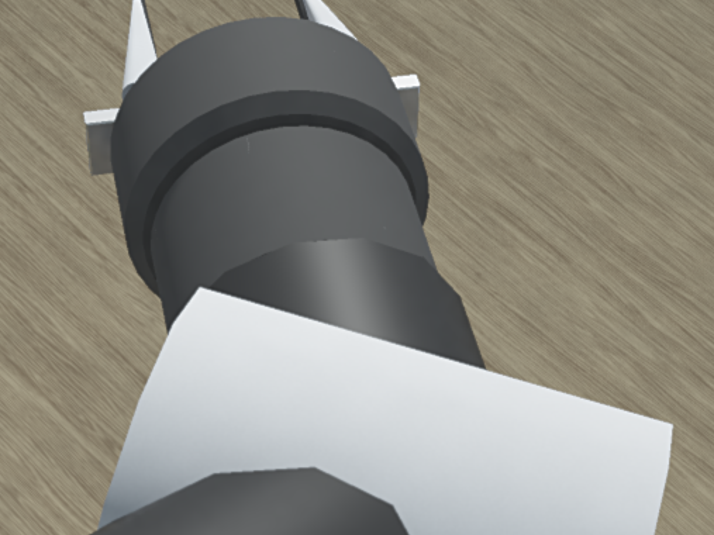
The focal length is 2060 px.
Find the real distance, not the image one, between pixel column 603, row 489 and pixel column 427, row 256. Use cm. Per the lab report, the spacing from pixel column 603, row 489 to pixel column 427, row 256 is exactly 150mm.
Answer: 15 cm
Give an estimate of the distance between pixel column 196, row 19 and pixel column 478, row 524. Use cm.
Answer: Straight line: 278.4 cm.
